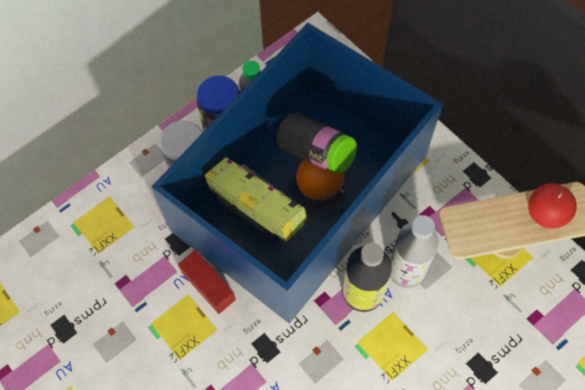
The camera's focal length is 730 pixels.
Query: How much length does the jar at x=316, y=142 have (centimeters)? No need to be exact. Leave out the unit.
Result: 13
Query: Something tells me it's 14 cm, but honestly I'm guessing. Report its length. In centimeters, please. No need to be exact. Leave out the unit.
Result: 13
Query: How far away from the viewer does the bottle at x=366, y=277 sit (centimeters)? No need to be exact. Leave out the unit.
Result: 104
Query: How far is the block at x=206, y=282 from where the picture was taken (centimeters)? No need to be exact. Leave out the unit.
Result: 116
